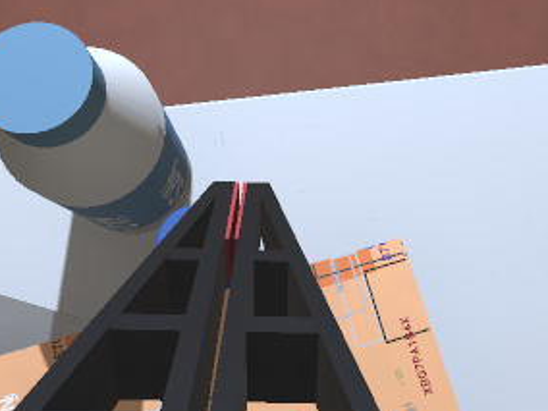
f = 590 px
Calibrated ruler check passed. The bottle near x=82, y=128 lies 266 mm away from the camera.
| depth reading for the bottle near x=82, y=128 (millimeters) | 266 |
